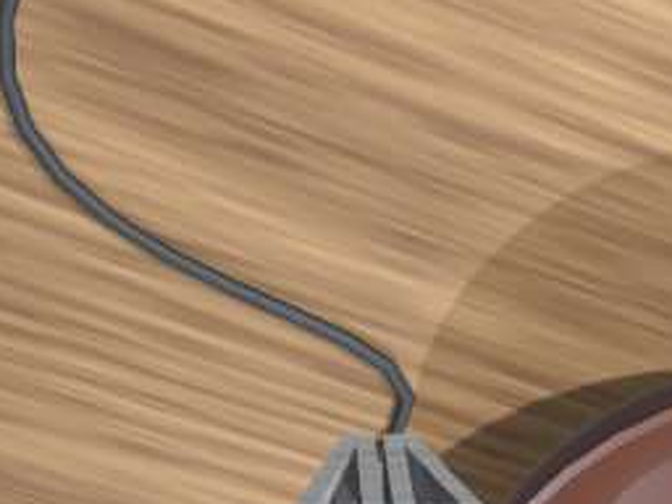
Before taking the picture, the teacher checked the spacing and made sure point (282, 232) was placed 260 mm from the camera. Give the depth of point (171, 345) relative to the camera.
268 mm.

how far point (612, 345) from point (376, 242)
It comes to 55 mm.

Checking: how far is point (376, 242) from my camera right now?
262 mm.

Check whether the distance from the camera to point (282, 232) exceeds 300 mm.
no

